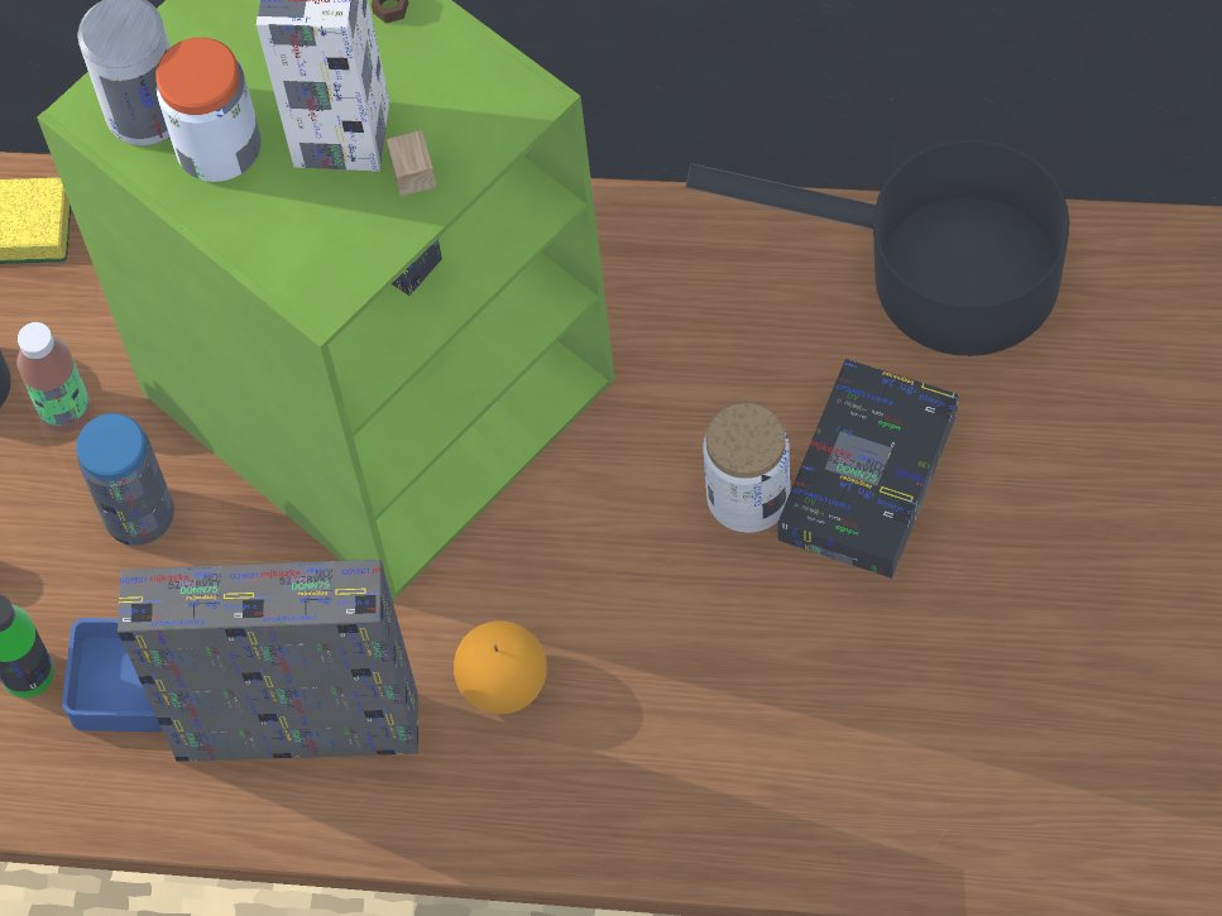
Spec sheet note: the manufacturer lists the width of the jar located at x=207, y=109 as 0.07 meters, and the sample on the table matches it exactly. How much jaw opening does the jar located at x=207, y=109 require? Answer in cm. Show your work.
Physical size = 7.0 cm (from the question)
Answer: 7.0 cm
